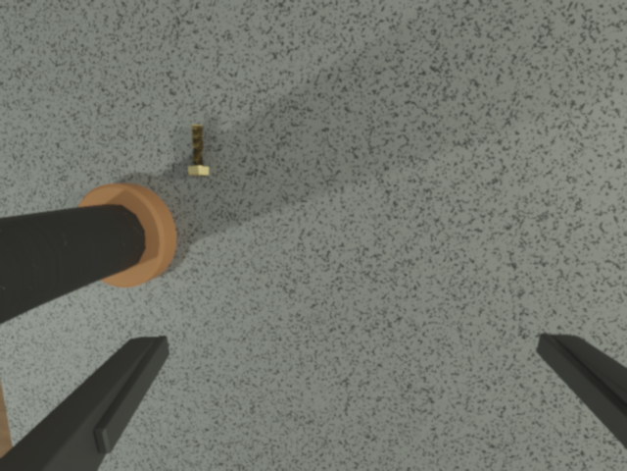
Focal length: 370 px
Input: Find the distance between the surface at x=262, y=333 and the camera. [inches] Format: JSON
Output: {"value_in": 12.7}
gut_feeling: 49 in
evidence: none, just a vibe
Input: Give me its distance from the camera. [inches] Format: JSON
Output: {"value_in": 12.7}
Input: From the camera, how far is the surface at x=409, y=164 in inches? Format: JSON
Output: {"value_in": 10.8}
